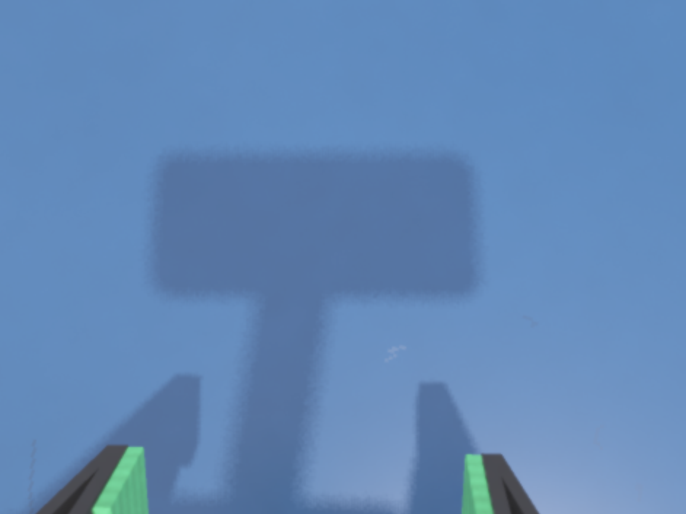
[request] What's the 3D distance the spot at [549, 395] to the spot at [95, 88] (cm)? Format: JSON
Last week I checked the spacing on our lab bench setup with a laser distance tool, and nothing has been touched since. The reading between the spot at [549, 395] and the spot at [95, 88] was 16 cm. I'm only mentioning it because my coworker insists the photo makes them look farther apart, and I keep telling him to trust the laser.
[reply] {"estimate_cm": 16}
